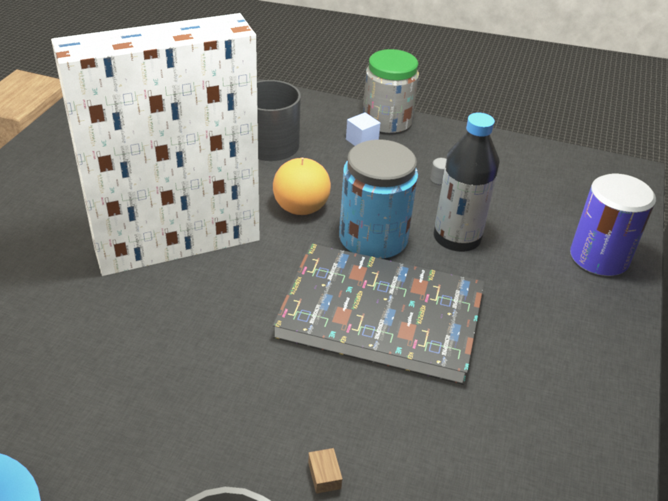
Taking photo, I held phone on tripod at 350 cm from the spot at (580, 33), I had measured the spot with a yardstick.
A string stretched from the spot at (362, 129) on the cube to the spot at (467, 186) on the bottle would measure 26 cm.
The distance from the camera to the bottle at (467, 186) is 92.3 cm.
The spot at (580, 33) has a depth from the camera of 350 cm.
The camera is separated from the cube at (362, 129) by 113.1 cm.
